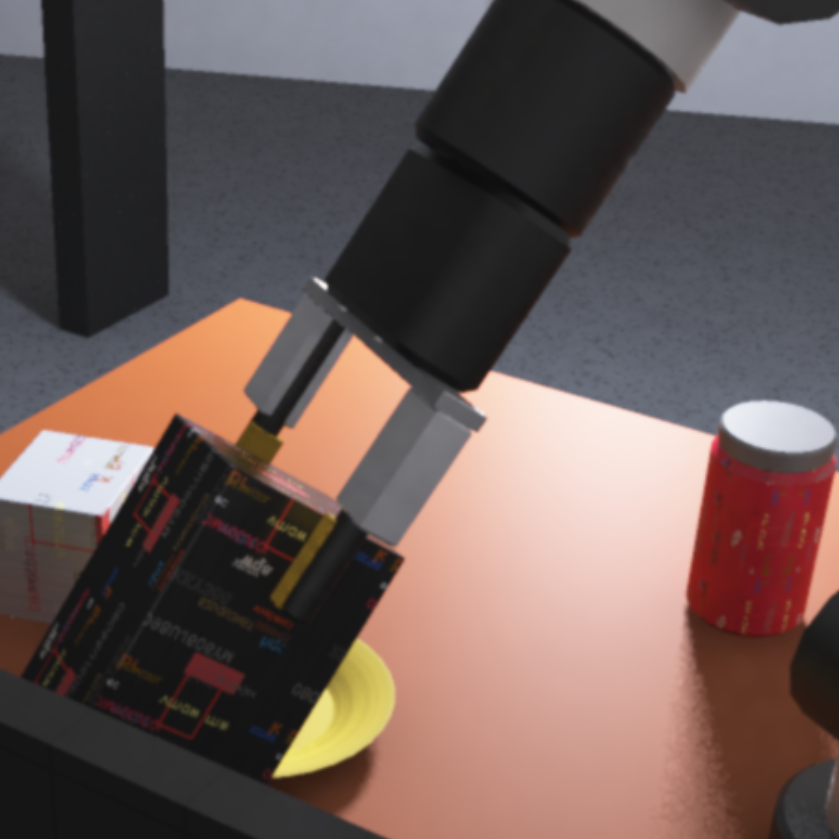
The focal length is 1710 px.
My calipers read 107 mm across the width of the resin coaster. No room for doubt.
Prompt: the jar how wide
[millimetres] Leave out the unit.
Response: 74

